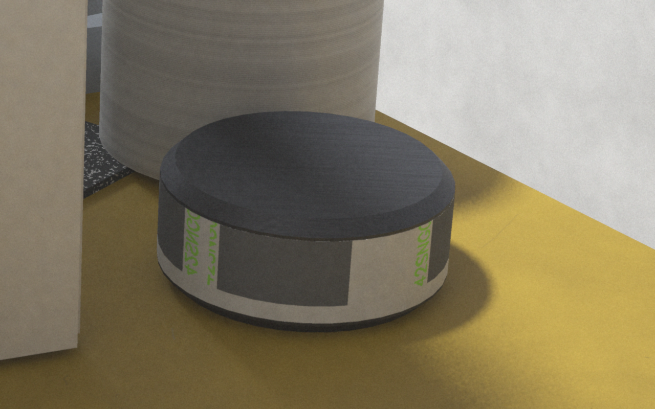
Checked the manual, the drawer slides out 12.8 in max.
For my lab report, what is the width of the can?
About 3.3 in across.

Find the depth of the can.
About 24.7 in.

